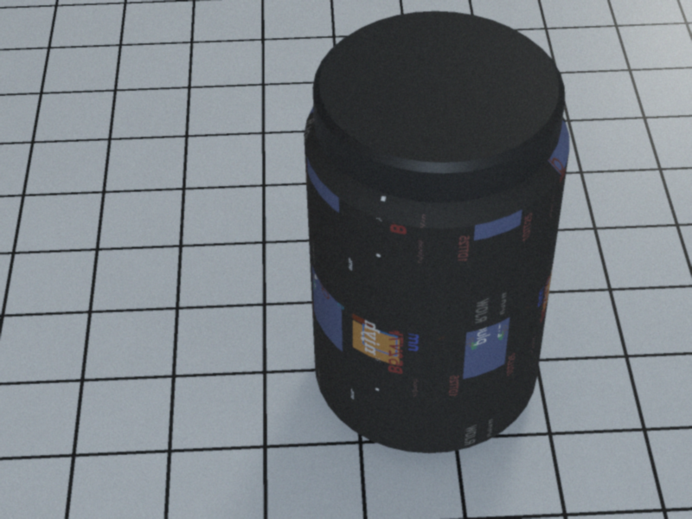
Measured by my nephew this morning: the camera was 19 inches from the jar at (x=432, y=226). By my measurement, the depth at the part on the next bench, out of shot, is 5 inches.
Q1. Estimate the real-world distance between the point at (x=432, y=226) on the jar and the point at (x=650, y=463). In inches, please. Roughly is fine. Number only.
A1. 7

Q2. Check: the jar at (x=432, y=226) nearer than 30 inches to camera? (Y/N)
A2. Y

